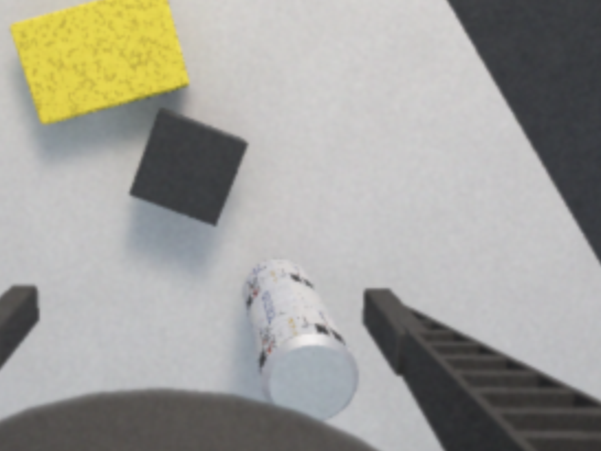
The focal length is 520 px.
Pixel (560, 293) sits 46 cm from the camera.
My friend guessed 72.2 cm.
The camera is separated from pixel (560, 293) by 46 cm.
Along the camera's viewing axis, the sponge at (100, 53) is 32.2 cm out.
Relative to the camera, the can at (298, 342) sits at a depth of 28.3 cm.
